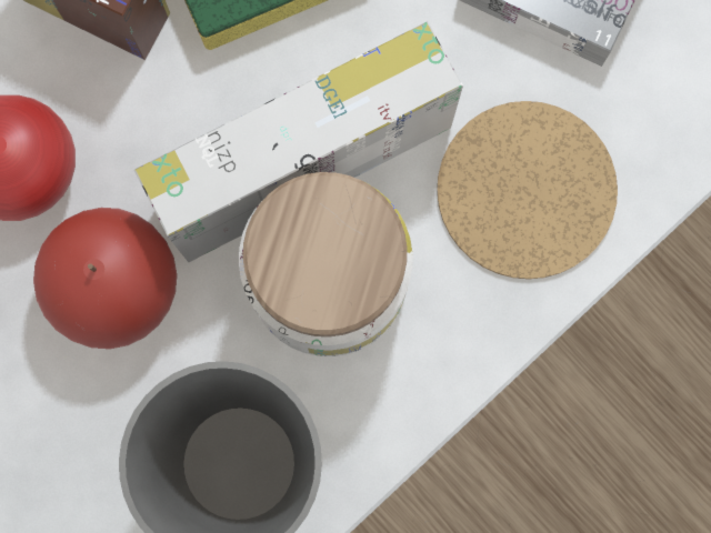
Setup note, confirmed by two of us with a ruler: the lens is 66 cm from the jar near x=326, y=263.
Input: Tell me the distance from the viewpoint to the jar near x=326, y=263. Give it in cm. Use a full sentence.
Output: The depth at the jar near x=326, y=263 is 66 centimeters.
